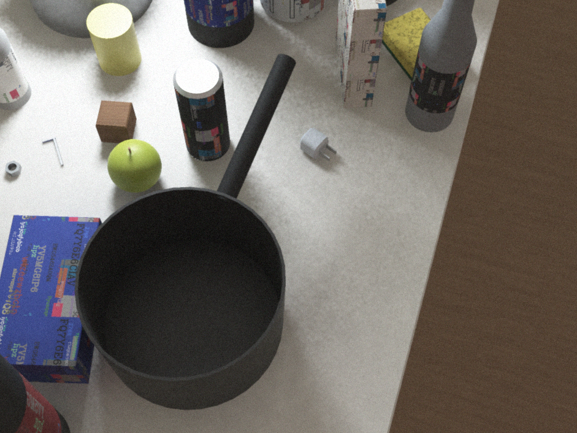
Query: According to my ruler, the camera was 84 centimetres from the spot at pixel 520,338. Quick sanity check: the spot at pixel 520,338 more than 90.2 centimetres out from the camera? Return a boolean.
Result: False
